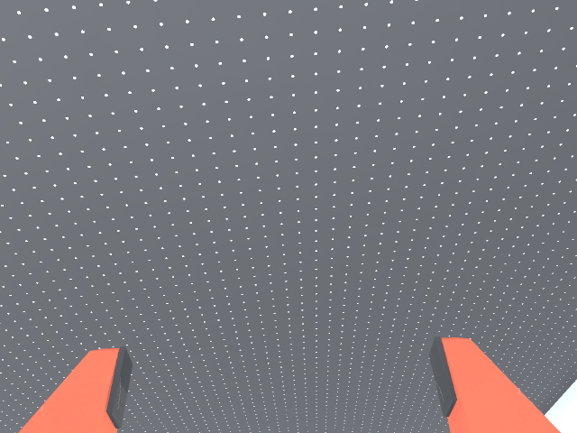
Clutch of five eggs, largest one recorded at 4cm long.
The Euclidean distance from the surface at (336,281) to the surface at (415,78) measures 26cm.
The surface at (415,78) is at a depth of 39cm.
